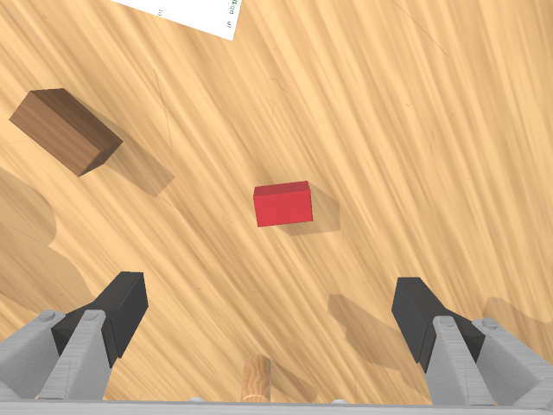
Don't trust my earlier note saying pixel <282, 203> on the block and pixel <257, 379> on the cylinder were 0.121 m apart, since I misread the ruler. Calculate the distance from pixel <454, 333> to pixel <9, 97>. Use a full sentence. The vector from pixel <454, 333> to pixel <9, 97> has a length of 0.274 m.
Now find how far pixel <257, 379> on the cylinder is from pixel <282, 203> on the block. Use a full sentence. The straight-line distance between pixel <282, 203> on the block and pixel <257, 379> on the cylinder is 0.152 m.
